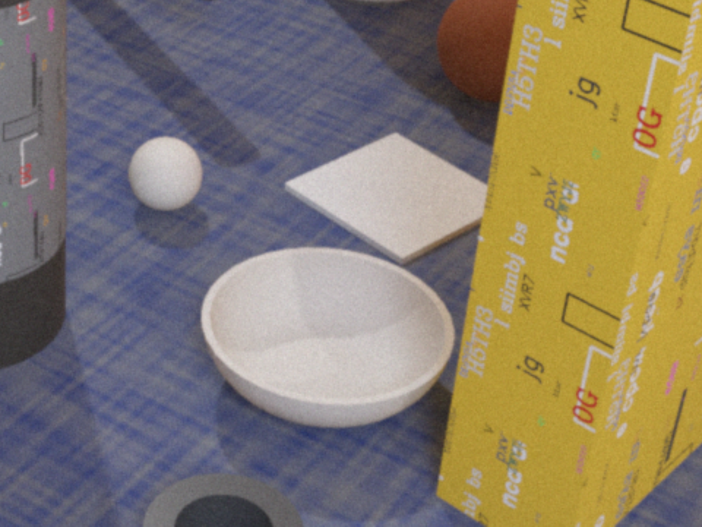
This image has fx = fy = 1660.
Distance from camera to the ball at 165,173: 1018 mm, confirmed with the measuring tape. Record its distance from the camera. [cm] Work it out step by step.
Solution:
Distance ≈ 101.8 cm (from the question)
Answer: 101.8 cm
